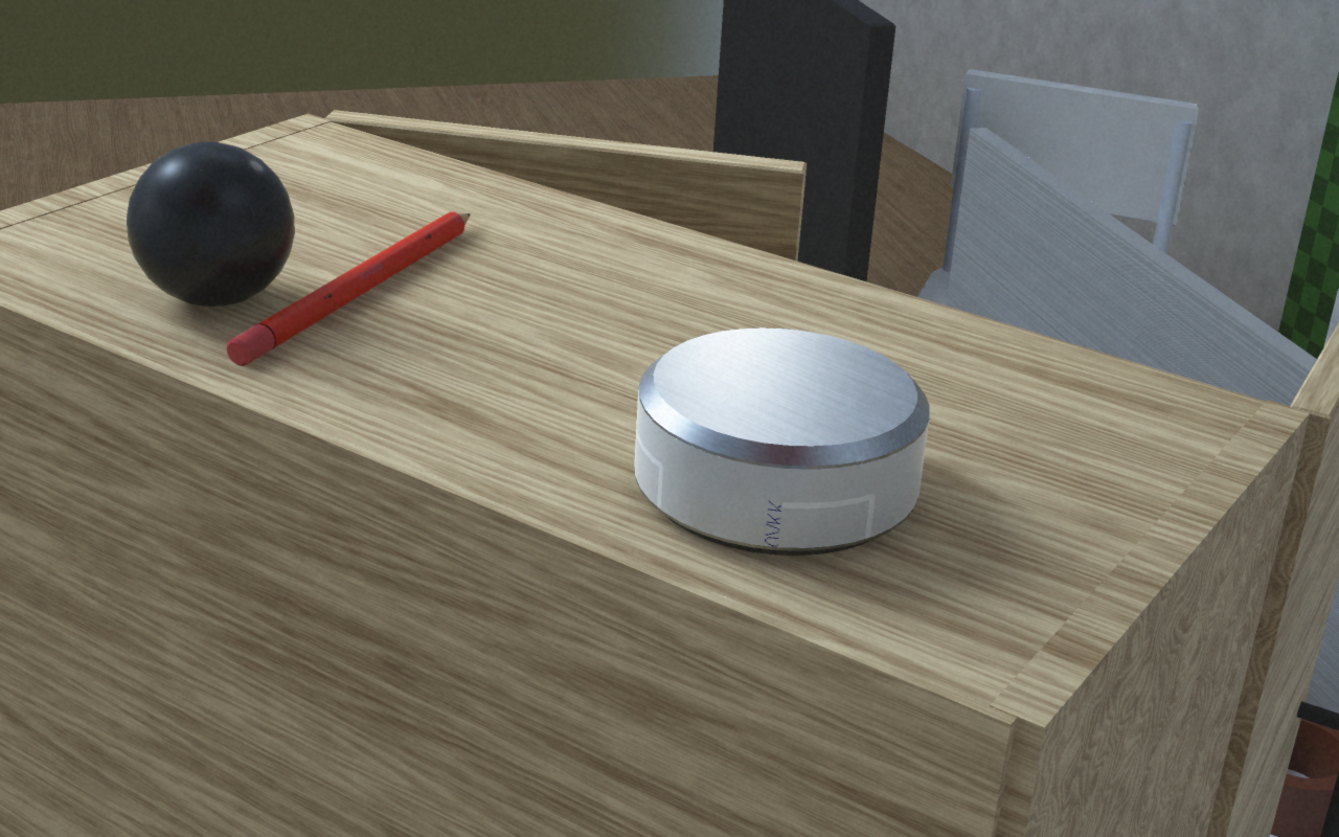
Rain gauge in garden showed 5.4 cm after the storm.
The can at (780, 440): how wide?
Around 8.2 cm across.
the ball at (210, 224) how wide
Around 5.5 cm across.
